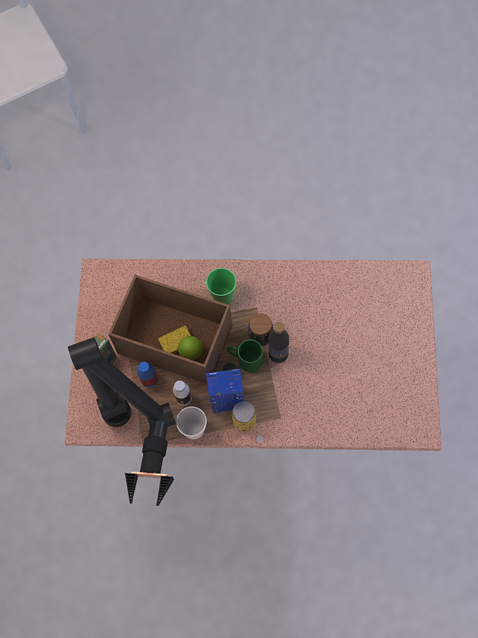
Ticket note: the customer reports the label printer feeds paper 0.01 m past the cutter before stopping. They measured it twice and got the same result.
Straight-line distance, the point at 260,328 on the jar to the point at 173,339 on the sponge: 0.27 m.
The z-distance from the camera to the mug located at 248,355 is 2.7 m.
